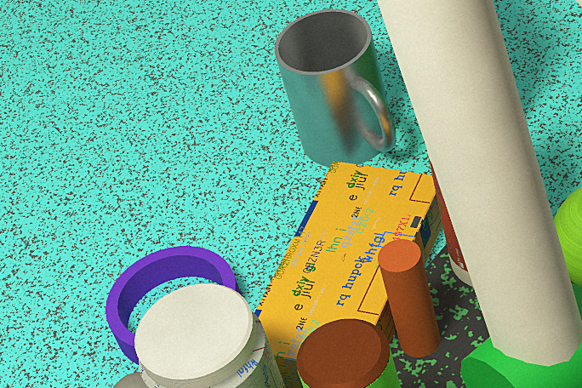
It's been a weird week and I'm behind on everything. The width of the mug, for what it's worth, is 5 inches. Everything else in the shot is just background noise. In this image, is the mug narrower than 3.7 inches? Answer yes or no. no
